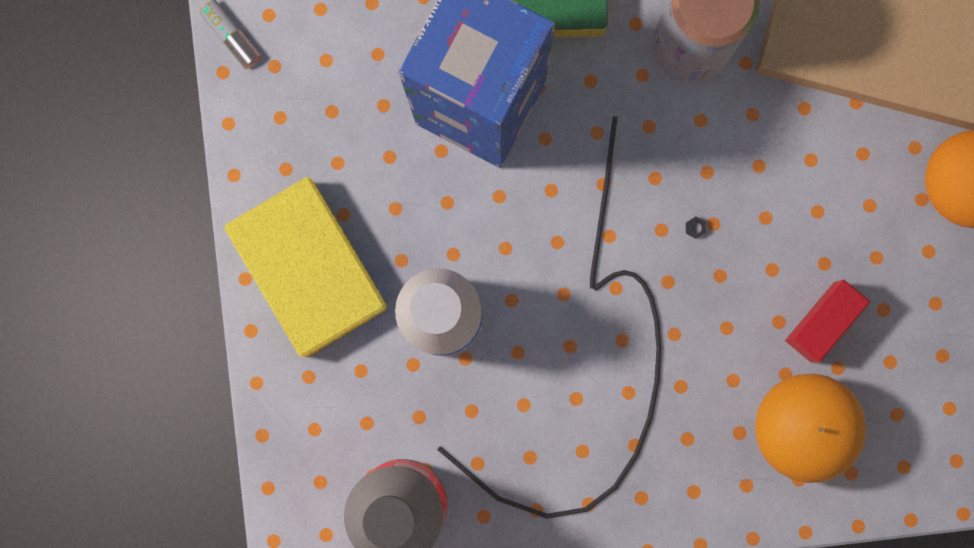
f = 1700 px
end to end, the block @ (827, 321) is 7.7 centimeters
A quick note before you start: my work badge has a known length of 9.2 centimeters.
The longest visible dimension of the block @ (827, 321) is 7.7 centimeters.
